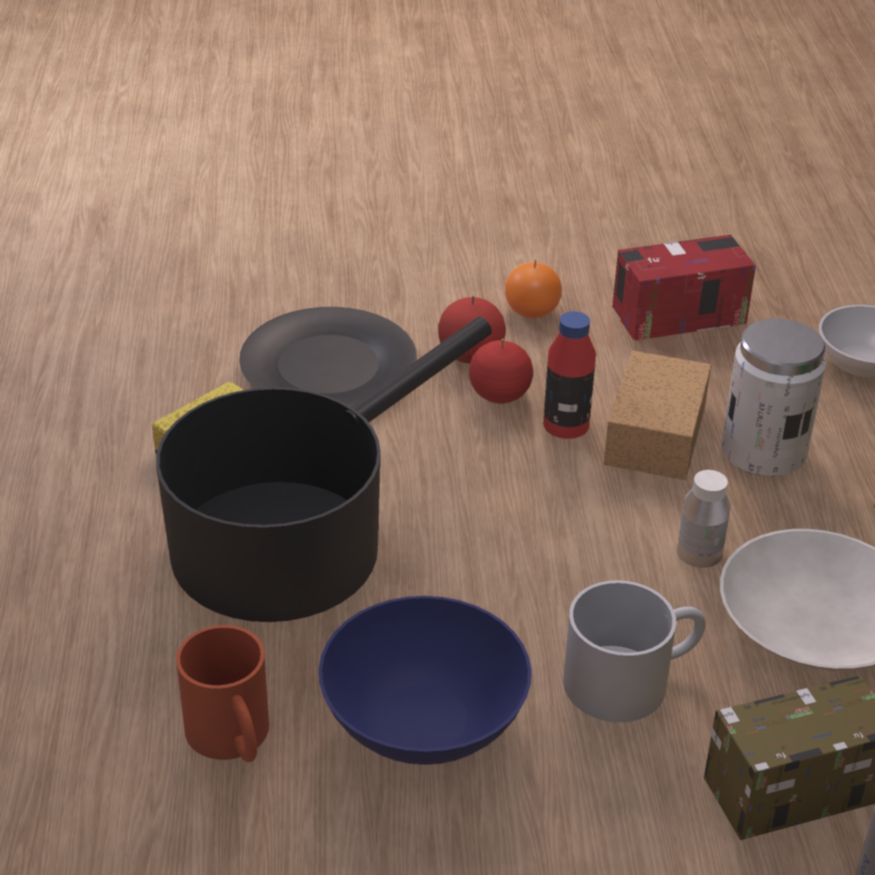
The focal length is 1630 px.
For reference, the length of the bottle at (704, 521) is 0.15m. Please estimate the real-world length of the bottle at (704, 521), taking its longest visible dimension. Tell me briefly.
0.15m.
